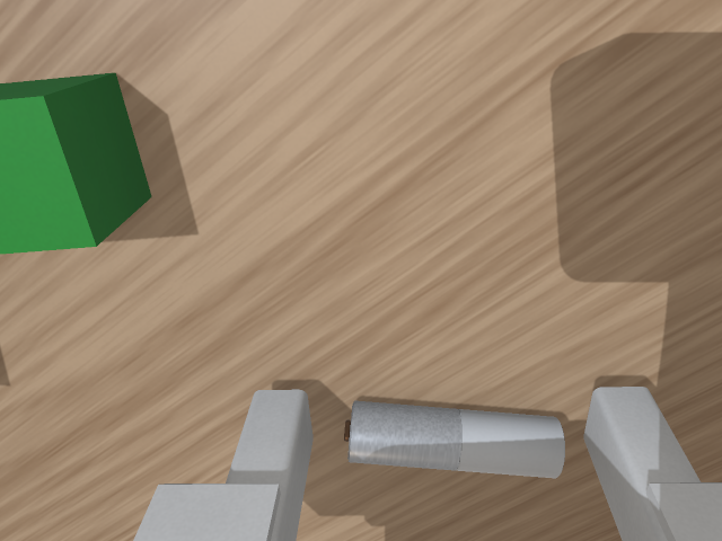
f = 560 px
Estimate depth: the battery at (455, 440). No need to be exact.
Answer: about 13 centimeters
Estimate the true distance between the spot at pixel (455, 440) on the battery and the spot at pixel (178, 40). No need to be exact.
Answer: about 10 centimeters
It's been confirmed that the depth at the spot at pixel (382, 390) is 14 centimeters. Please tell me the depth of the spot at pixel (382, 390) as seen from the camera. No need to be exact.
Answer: 14 centimeters
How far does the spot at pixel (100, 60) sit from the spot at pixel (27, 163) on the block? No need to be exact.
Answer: about 3 centimeters
